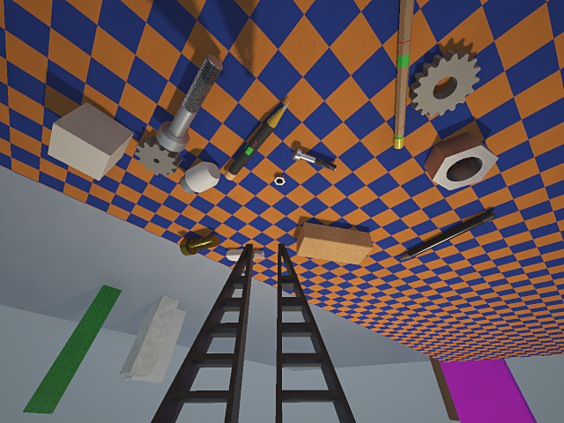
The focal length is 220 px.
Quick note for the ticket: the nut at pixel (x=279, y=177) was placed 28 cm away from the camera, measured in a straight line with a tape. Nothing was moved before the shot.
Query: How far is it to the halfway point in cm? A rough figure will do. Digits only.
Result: 14
